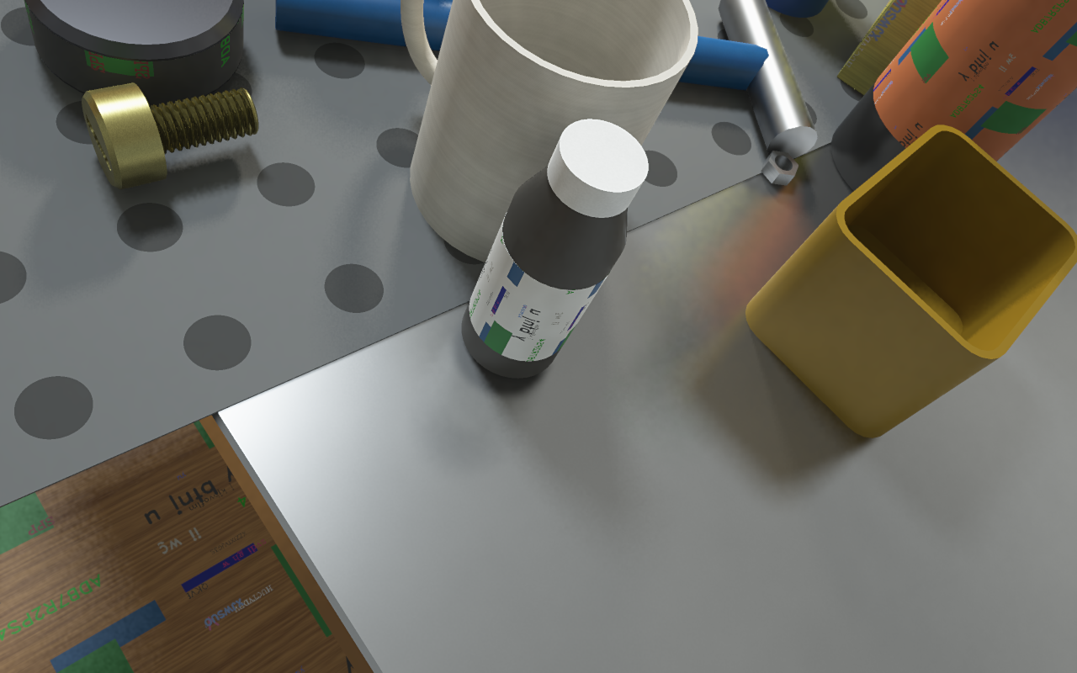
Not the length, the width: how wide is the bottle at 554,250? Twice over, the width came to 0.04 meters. 0.04 meters
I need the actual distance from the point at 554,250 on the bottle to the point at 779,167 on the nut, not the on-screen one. 0.23 meters
